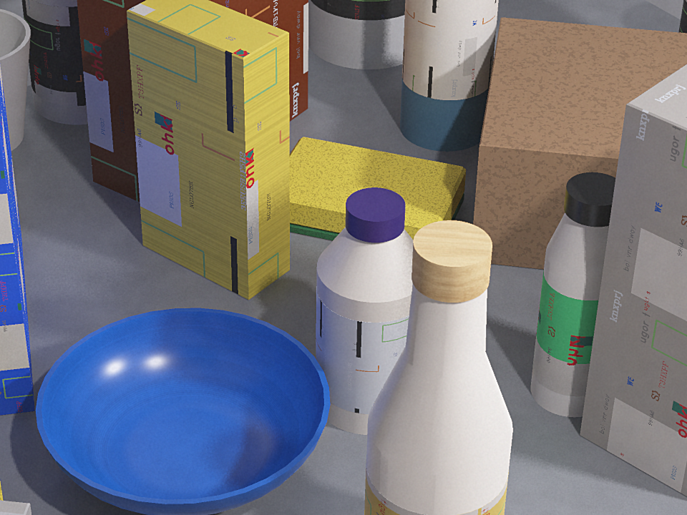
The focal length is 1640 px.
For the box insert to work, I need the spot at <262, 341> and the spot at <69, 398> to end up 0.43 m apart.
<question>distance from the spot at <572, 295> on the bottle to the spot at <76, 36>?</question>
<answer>Approximately 0.412 m</answer>
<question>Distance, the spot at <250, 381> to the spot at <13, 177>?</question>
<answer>Approximately 0.197 m</answer>
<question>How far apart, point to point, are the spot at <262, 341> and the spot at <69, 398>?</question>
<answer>Approximately 0.109 m</answer>
